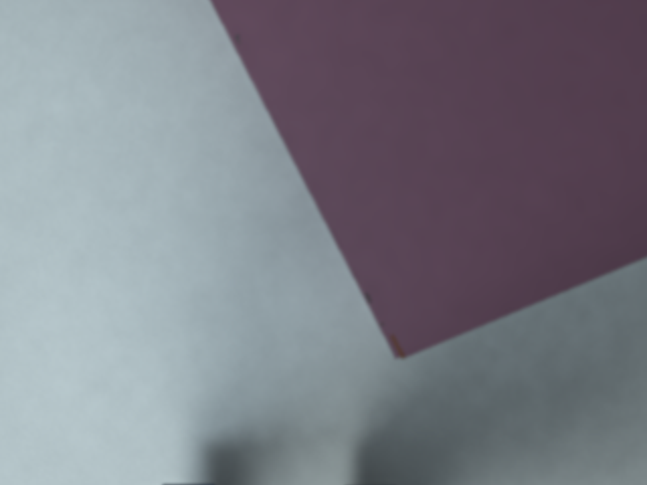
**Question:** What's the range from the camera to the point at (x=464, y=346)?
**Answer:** 11.6 centimetres.

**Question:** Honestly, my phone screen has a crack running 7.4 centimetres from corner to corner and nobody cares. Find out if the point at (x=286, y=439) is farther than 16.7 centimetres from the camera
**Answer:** No.

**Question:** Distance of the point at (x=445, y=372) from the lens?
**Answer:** 11.8 centimetres.

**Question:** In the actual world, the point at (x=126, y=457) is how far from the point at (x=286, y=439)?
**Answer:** 2.9 centimetres.

